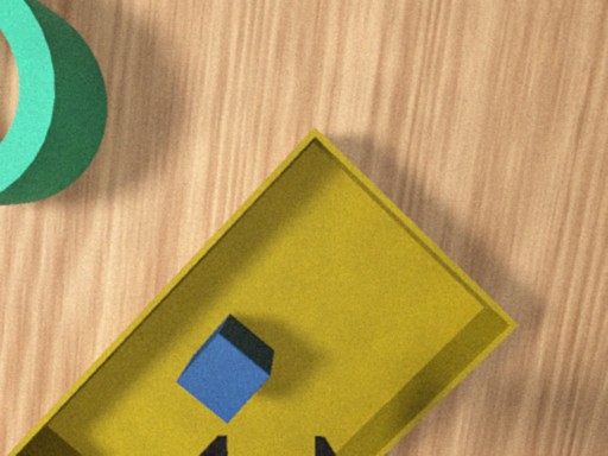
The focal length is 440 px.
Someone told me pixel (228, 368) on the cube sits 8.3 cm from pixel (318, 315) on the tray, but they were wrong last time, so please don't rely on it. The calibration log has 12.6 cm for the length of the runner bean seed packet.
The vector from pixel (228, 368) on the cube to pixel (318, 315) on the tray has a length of 5.5 cm.
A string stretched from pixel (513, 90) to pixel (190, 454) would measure 25.9 cm.
